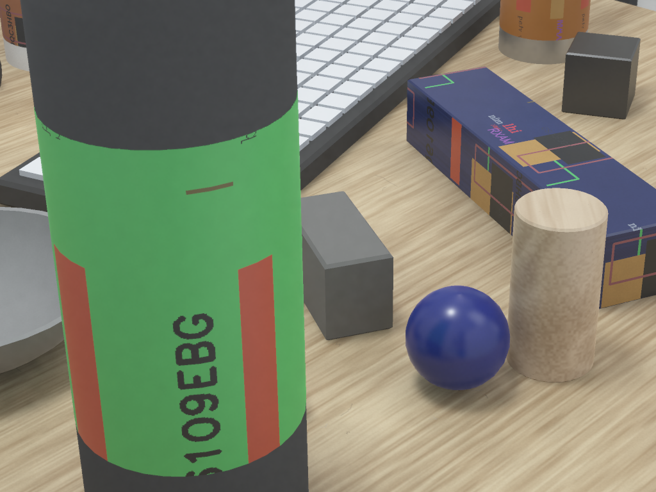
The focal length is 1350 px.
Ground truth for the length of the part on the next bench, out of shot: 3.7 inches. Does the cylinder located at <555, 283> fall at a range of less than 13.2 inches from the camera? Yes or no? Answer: No
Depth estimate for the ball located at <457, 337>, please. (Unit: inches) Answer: About 19.5 inches
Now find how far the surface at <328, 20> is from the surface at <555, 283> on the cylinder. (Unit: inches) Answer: About 14.9 inches
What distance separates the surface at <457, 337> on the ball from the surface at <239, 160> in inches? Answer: About 6.1 inches
